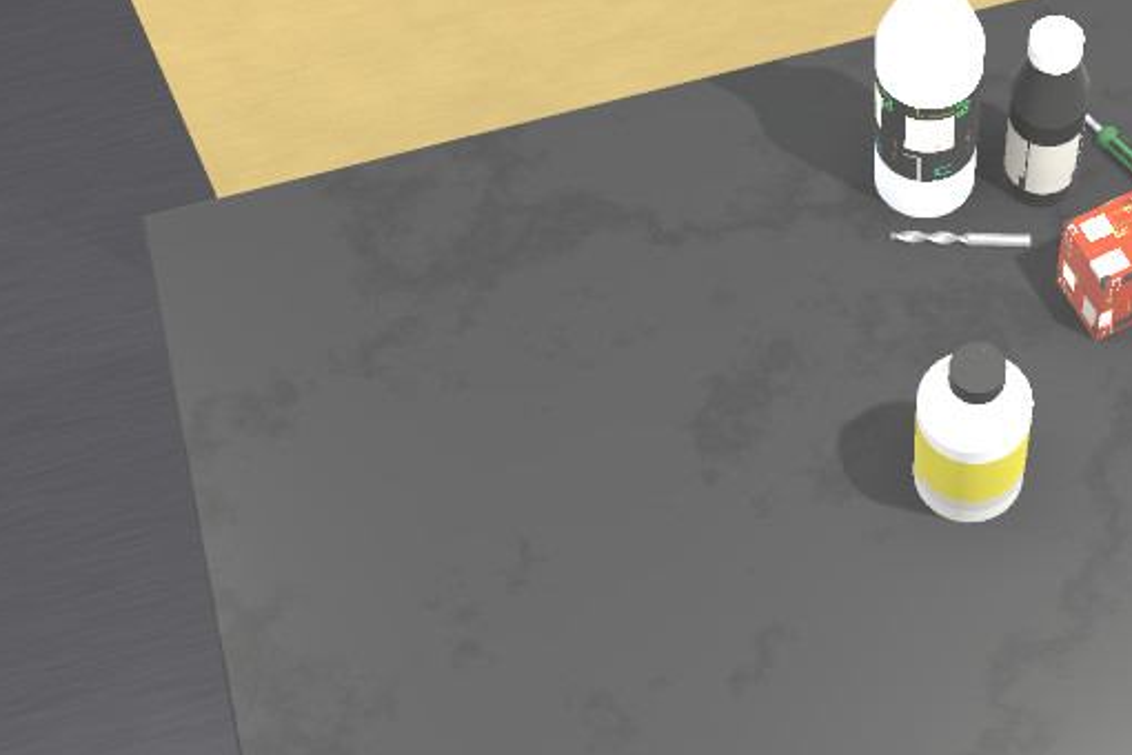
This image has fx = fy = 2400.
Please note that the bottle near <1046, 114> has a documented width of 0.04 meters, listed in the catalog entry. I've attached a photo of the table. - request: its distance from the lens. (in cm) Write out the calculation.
True size = 4.0 cm (as stated)
Endpoints: (1011, 106), (1084, 116)
Size in the image = sqrt((1084 - 1011)^2 + (116 - 106)^2) = 74 px
Depth = focal length * true size / size in the image = 2400 * 4.0 / 74 = 129.7 cm
